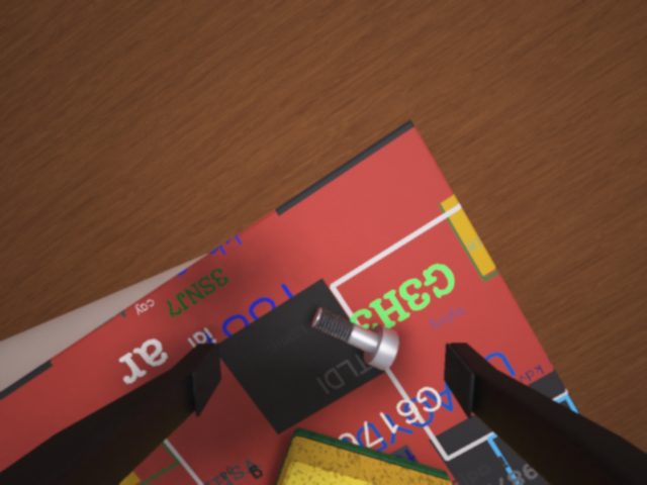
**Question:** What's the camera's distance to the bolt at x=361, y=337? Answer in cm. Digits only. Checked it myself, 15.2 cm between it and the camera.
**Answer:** 15.2

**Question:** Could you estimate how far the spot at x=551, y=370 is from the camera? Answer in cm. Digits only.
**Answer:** 17.3

